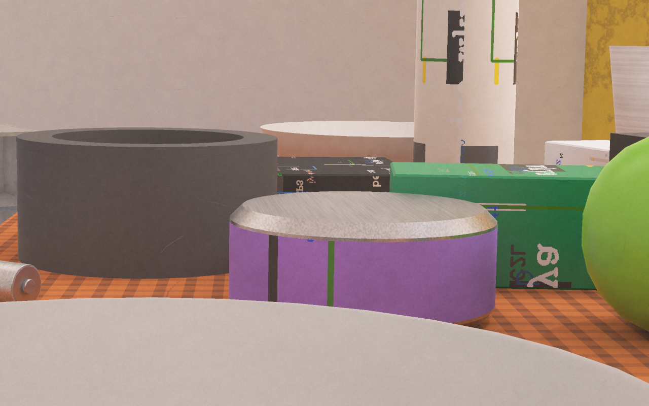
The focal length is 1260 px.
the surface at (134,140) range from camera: 53.8 centimetres.
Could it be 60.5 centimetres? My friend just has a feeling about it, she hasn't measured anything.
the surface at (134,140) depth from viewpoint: 53.8 centimetres.
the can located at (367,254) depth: 35.9 centimetres.
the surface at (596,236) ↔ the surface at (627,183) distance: 1.8 centimetres.
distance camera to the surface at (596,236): 36.7 centimetres.
